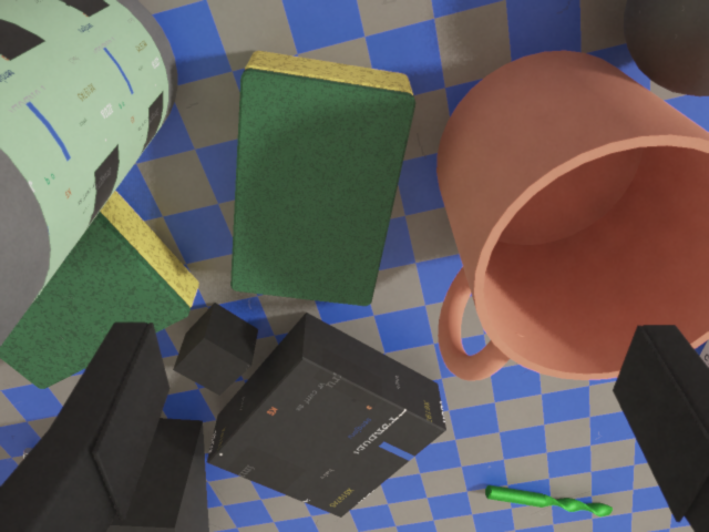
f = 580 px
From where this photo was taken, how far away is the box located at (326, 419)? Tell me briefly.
295 mm, roughly.

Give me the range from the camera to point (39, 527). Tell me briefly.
Estimated at 91 mm.

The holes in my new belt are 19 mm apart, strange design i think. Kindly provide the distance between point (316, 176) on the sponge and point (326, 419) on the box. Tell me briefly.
I get 134 mm.

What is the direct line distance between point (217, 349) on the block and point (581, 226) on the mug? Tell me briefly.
181 mm

